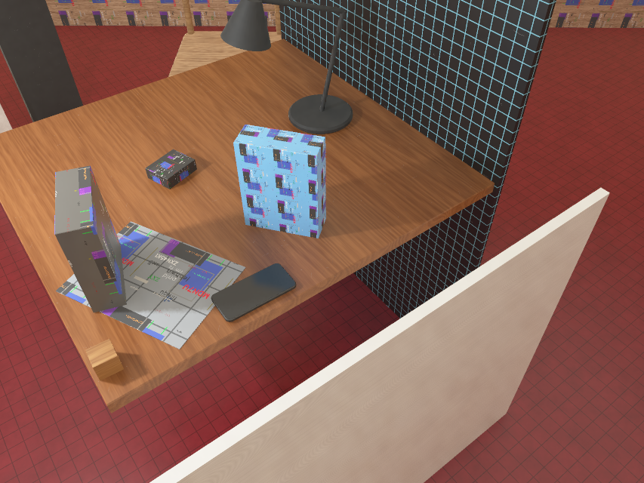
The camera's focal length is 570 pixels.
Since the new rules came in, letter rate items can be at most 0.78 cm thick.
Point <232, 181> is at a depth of 130 cm.
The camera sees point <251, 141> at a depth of 105 cm.
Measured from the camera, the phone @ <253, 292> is 106 cm away.
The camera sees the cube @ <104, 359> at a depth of 93 cm.
